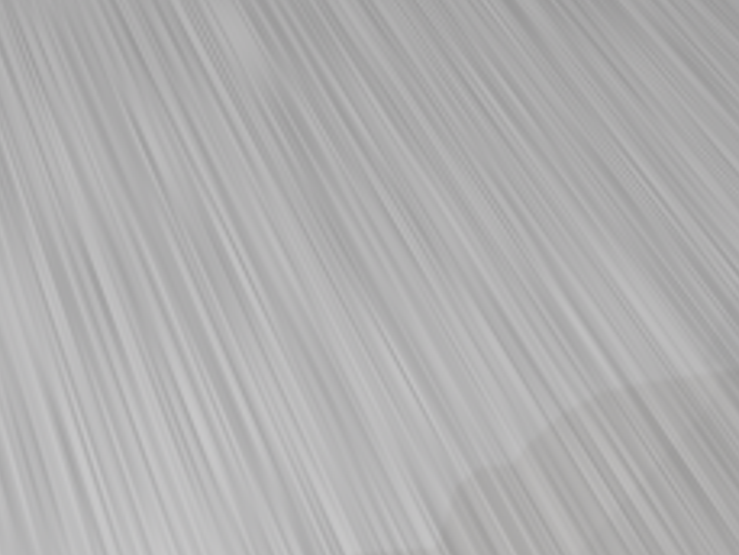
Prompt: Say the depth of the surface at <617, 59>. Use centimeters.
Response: 28.9 cm.

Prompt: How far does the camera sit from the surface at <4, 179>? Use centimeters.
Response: 23.4 cm.

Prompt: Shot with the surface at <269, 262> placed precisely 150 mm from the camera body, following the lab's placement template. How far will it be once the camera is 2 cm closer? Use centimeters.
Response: 13 cm.

